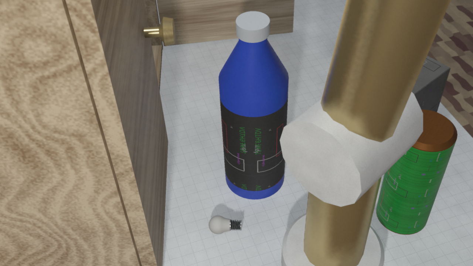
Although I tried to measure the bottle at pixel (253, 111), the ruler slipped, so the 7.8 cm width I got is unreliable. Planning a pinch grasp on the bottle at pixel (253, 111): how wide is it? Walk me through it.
Depth ≈ 53.3 cm
Edges: (220, 104), (287, 106)
Span in pixels = √((287 - 220)² + (106 - 104)²) = 67 px
Focal length ≈ 550 px
Physical span = depth × span in pixels / focal length = 53.3 × 67 / 550 = 6.5 cm
